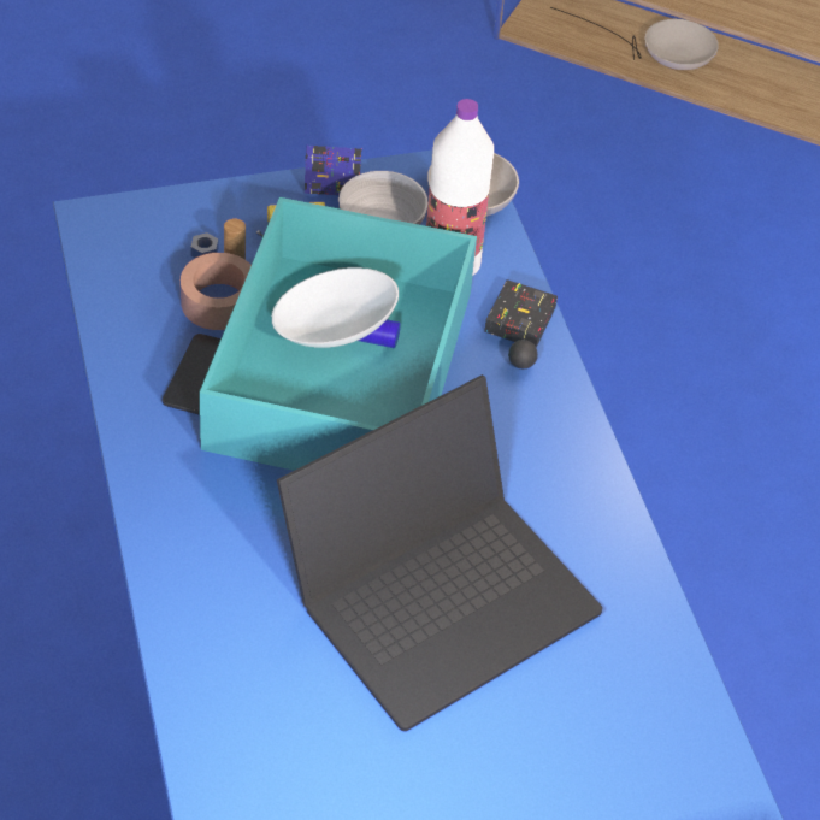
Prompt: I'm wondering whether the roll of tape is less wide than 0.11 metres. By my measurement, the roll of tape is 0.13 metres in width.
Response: no

